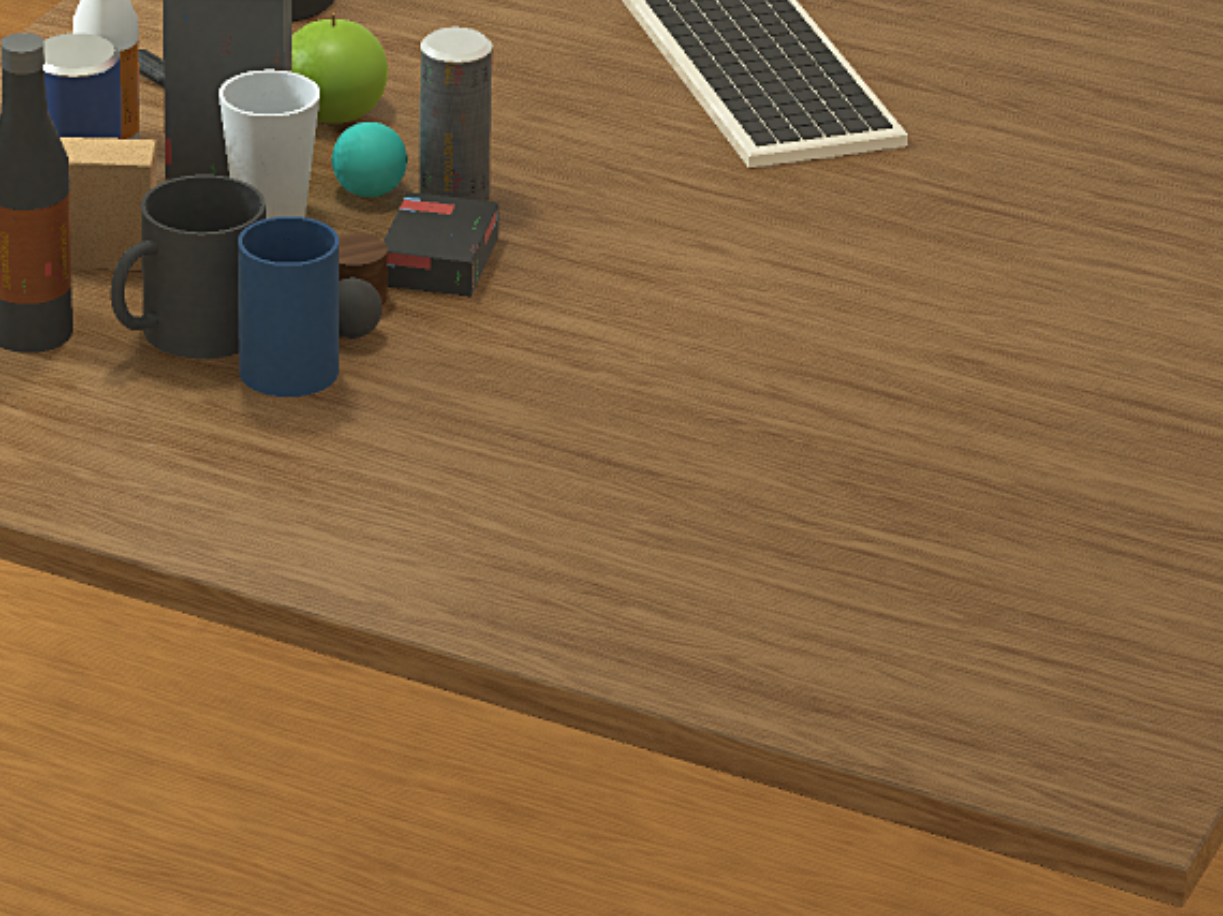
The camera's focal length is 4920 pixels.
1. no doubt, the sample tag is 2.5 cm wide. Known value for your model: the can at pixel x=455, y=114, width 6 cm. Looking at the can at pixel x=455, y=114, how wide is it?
6 cm
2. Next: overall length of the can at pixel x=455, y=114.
15 cm
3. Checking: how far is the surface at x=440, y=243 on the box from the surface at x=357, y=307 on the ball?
14 cm
